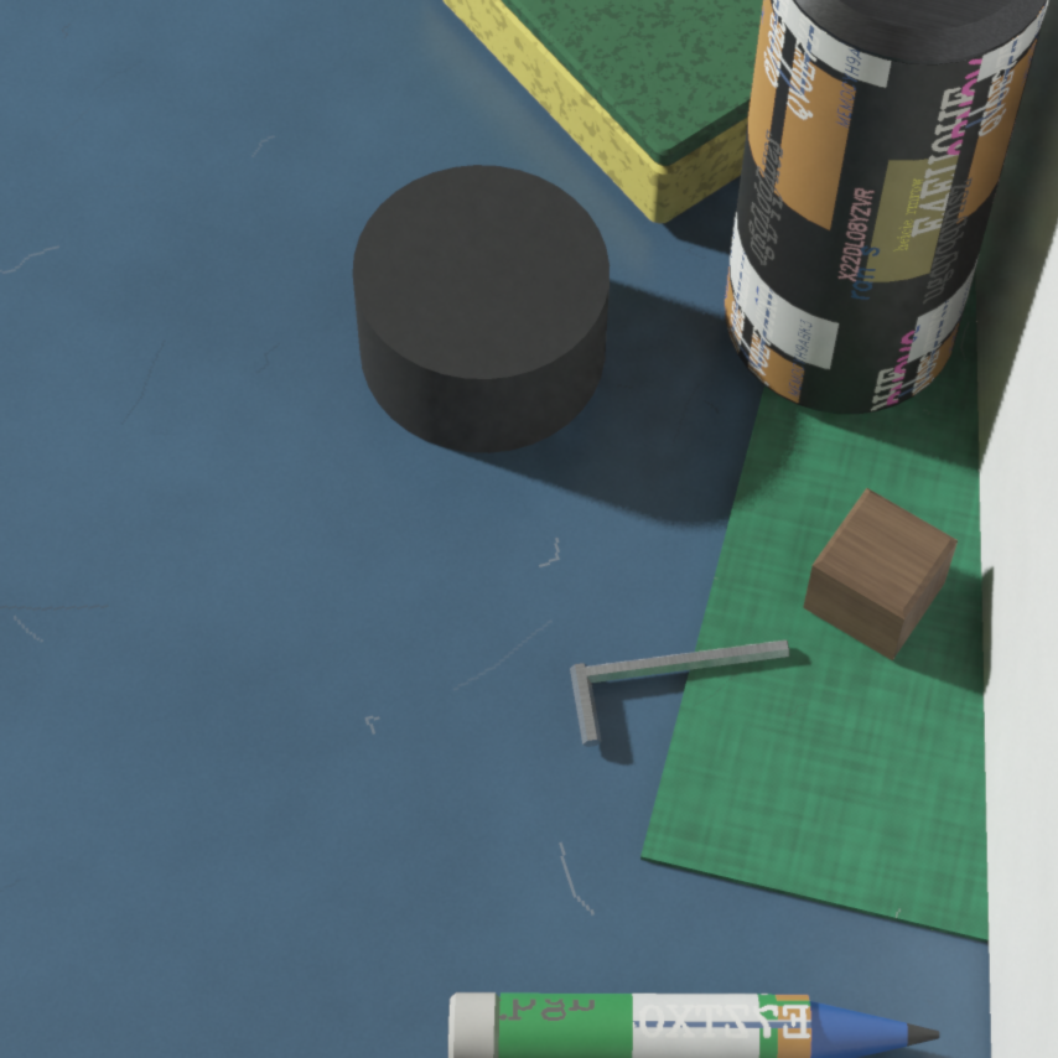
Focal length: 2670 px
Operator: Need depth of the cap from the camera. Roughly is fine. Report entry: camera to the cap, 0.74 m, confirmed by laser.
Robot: 0.74 m
